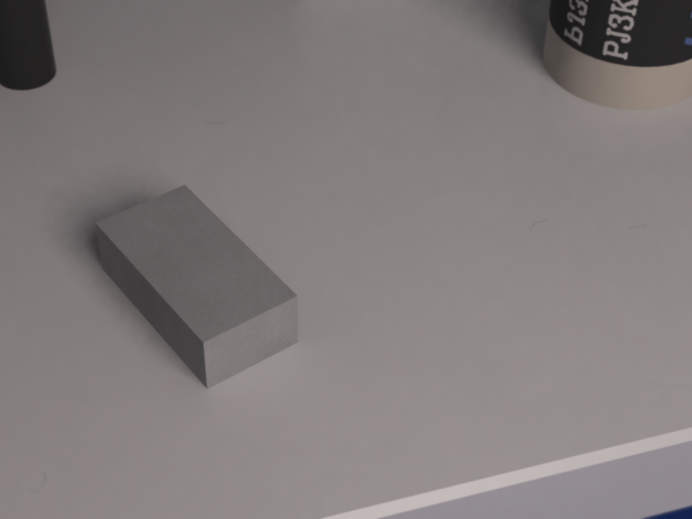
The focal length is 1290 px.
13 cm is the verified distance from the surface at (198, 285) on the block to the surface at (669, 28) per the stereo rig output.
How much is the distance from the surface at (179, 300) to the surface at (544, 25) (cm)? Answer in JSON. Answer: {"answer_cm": 14.7}
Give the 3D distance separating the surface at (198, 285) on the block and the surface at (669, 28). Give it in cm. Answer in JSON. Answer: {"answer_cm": 13}
